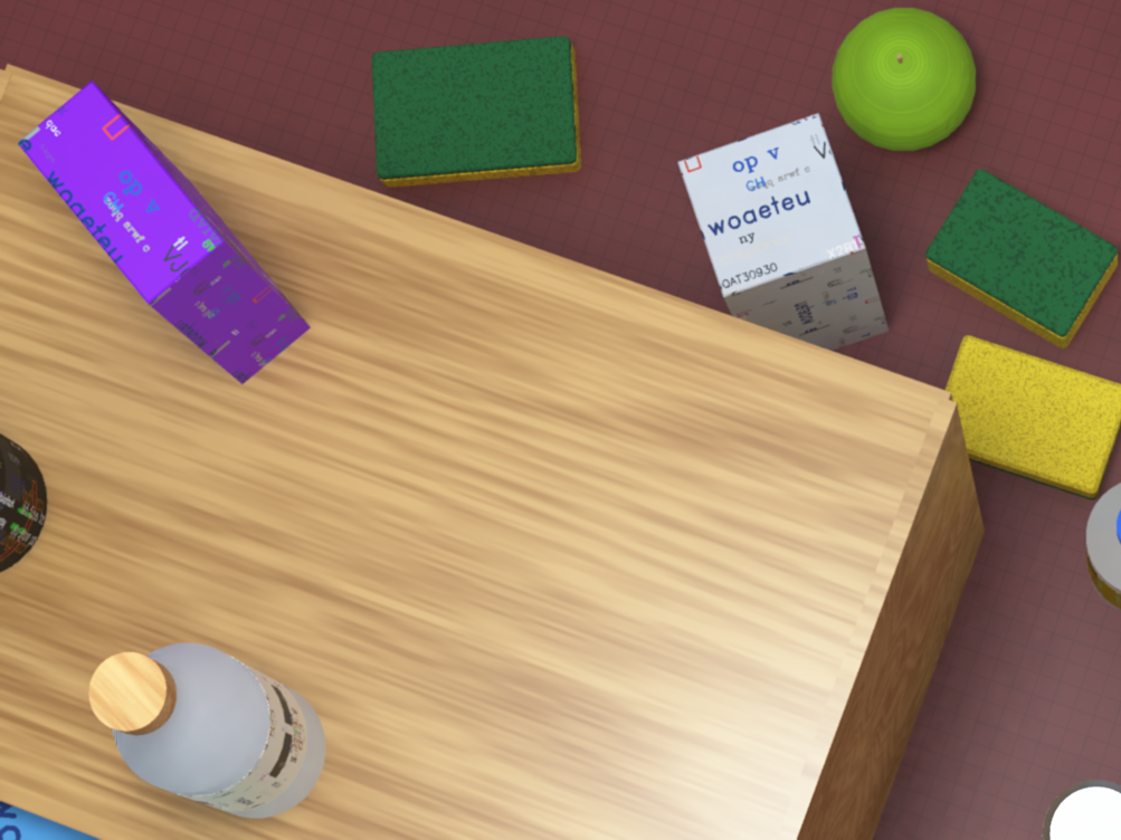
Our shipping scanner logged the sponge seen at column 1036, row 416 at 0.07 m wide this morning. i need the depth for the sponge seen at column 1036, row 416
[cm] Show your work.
Physical size = 7.0 cm (your figure)
Edge pixels: (1011, 474), (1048, 361)
Size in pixels = sqrt((1048 - 1011)^2 + (474 - 361)^2) = 119 px
Focal length: about 3880 px
Distance = focal length * physical size / size in pixels = 3880 * 7.0 / 119 = 228.2 cm
